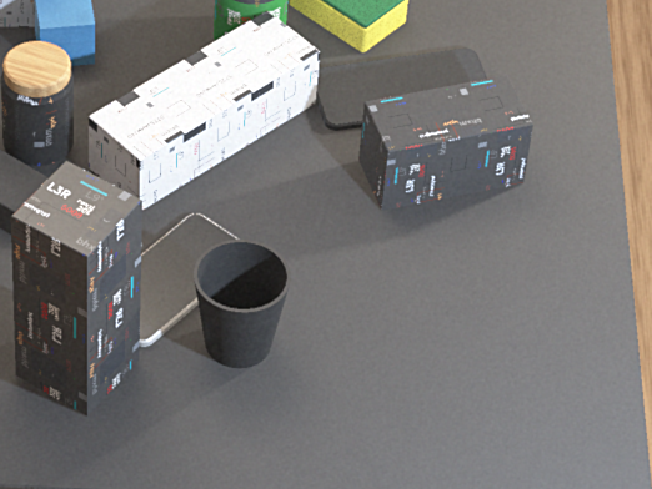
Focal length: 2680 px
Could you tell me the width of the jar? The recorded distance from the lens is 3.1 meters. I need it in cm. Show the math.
Distance ≈ 310.0 cm, as given
Endpoints: (1, 103), (73, 103)
Size in the image = 73 - 1 = 72 px
Actual size = distance * size in the image / focal length = 310.0 * 72 / 2680 = 8.3 cm
